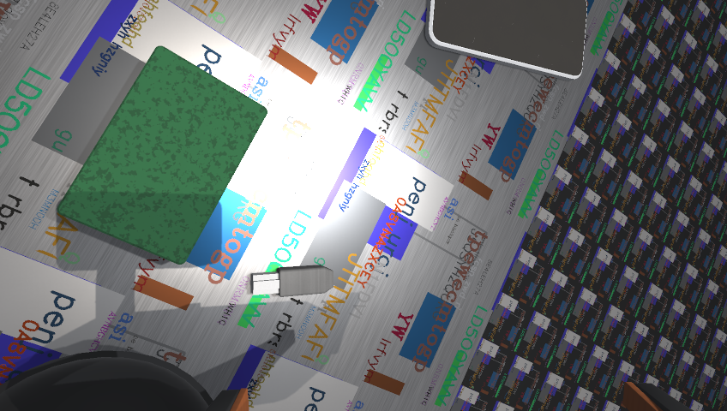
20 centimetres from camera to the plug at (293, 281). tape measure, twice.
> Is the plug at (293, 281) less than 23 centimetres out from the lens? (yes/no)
Yes
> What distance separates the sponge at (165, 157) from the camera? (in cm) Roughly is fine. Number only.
16
